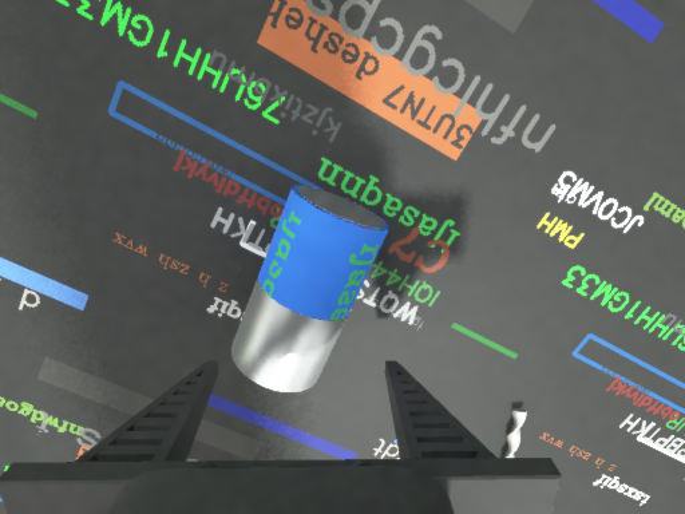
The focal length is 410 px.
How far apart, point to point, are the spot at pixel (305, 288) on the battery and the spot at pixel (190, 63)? roughly 3.1 inches
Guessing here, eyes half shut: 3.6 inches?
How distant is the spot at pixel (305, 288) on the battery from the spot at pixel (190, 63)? roughly 3.1 inches
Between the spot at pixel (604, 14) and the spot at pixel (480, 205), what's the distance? roughly 2.7 inches
